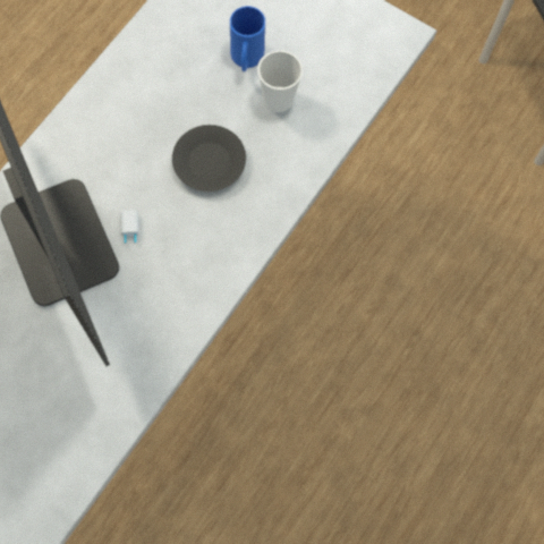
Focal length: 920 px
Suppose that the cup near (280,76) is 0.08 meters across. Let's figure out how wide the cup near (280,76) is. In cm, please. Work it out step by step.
Actual size = 8.0 cm, as given
Answer: 8.0 cm
